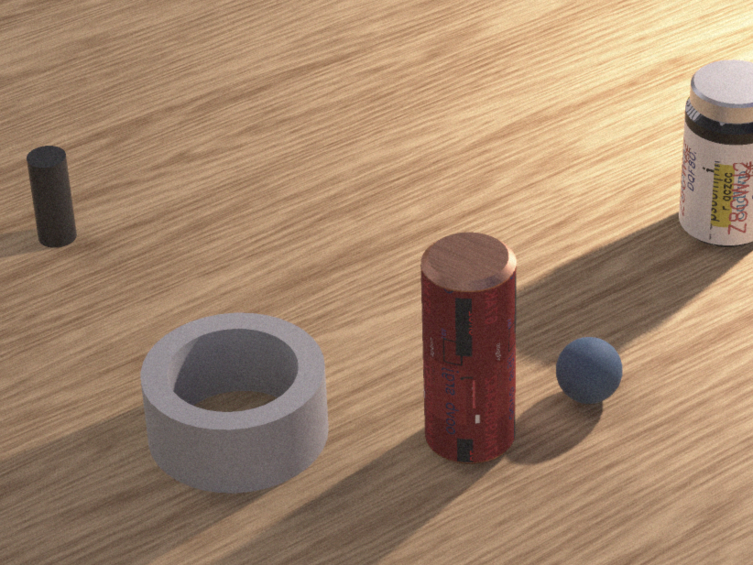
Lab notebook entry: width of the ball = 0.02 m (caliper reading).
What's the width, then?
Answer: 0.02 m.
